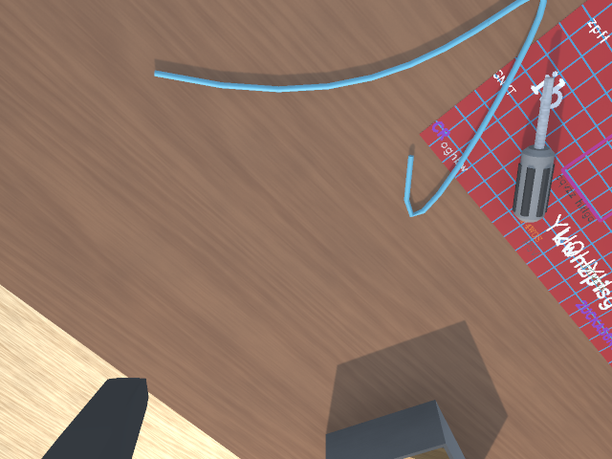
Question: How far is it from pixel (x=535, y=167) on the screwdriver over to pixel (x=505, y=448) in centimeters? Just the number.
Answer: 24.4

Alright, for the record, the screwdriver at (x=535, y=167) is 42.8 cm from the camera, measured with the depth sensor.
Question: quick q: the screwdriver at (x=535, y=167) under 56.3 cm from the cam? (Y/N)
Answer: Y

